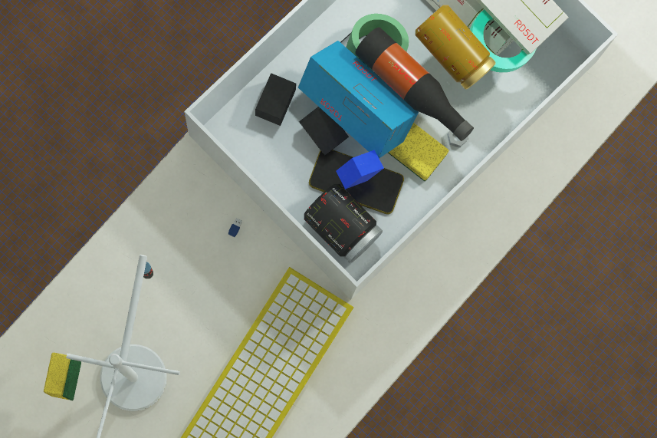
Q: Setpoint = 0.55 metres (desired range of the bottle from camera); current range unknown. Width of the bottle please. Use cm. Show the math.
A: Depth ~ 261.4 cm
Opposite edges: (404, 99), (429, 73)
Size in the image = sqrt((429 - 404)**2 + (99 - 73)**2) = 36 px
Focal length ~ 1590 px
Real size = depth * size in the image / focal length = 261.4 * 36 / 1590 = 5.9 cm
